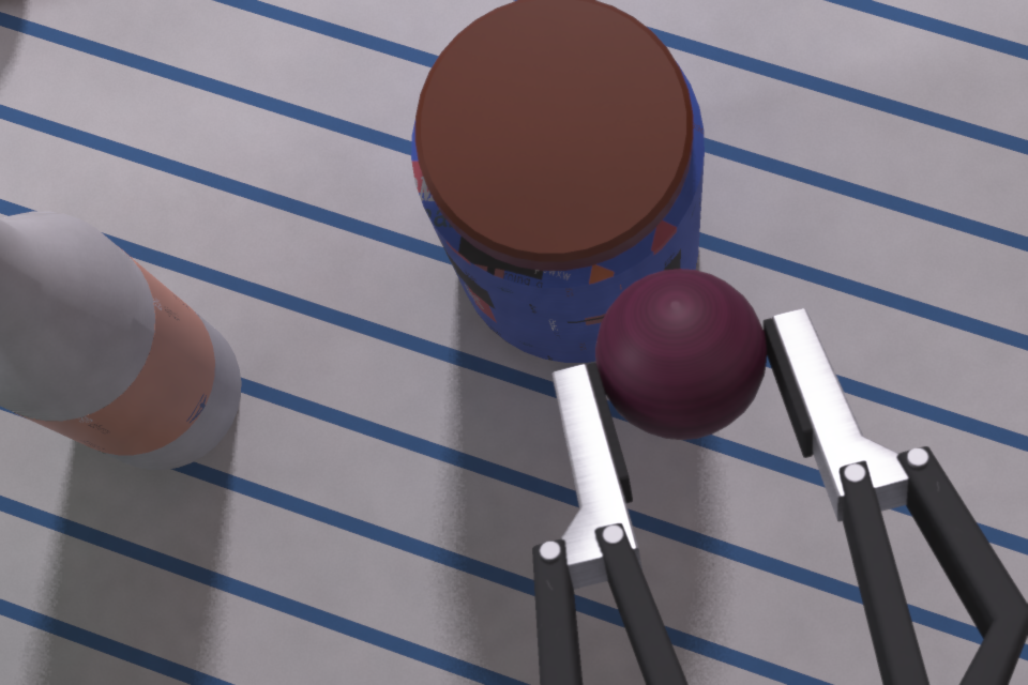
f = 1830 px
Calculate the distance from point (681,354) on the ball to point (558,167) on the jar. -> It's about 10.9 cm.
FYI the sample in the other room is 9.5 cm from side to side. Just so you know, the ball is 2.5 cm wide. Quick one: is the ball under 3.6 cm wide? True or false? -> true
